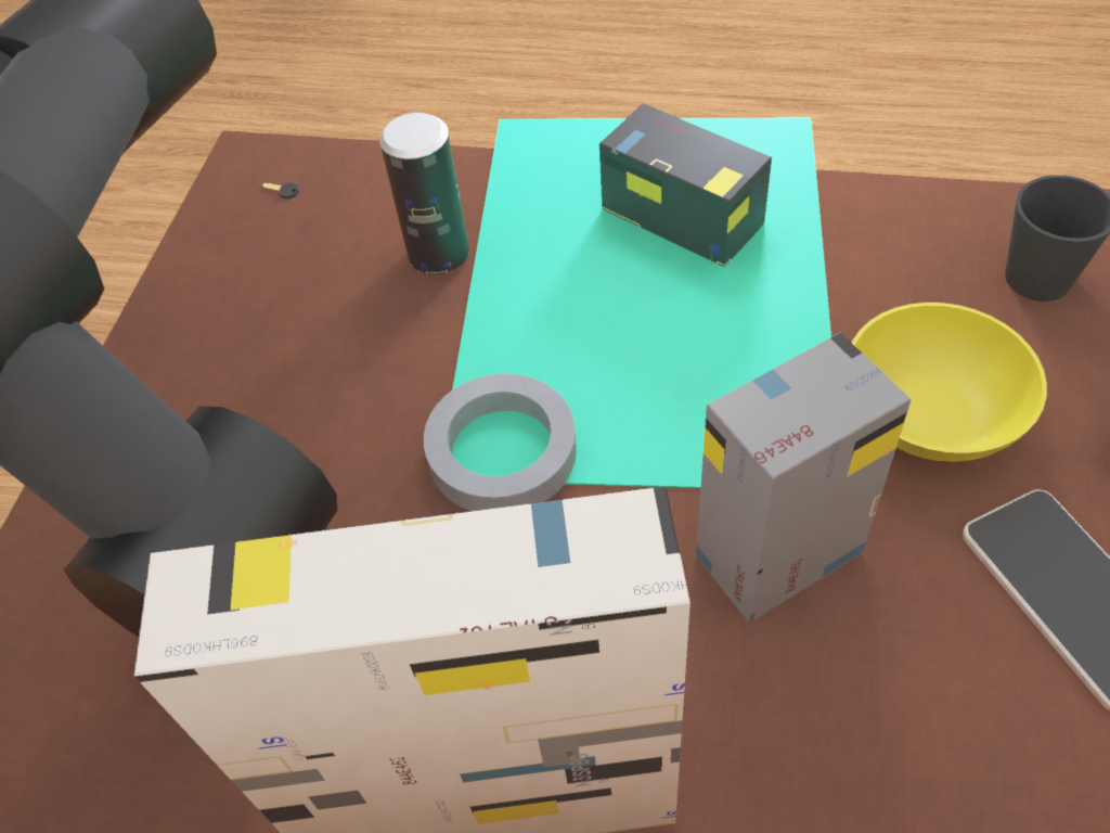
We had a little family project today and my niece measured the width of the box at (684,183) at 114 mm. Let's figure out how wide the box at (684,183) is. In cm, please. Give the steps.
Real span = 11.4 cm, as given
So the width is 11.4 cm.
